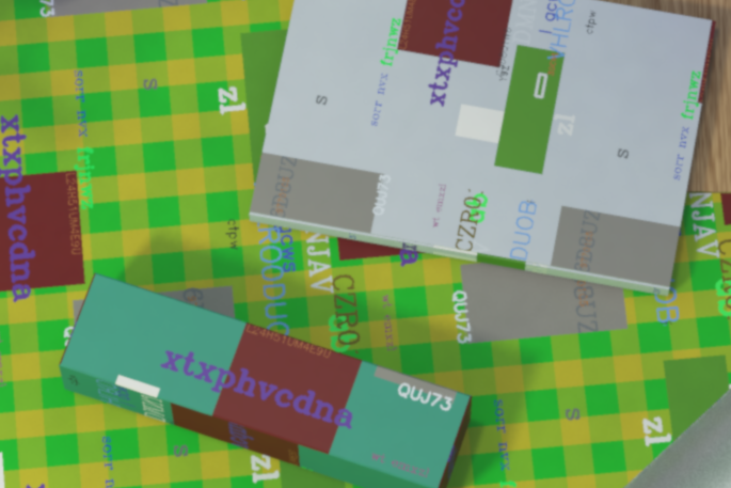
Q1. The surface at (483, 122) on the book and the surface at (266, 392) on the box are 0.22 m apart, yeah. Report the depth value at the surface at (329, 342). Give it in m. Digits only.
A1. 2.48

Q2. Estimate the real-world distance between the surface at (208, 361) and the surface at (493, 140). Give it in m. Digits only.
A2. 0.22

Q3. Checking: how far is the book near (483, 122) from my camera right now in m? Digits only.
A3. 2.51

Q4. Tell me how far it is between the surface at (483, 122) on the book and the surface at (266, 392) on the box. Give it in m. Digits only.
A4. 0.22

